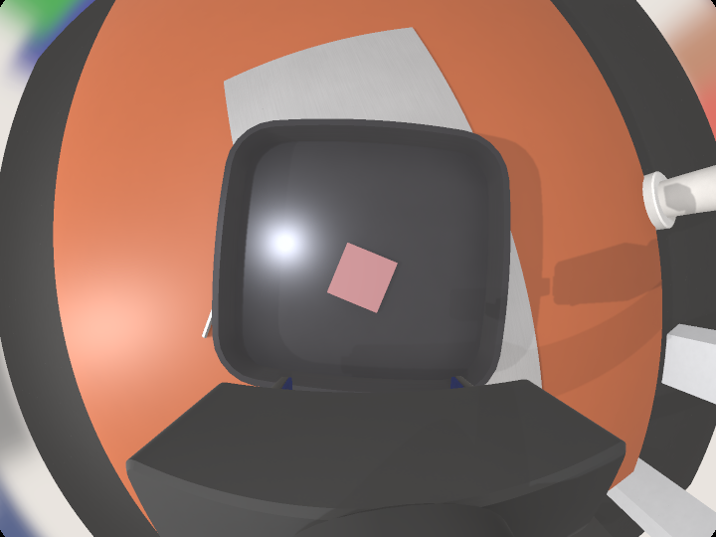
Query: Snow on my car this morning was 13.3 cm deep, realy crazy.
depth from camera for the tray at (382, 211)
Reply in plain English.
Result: Estimated at 25.1 cm.
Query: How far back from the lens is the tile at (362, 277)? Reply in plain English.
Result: It's roughly 24.8 cm from the lens.
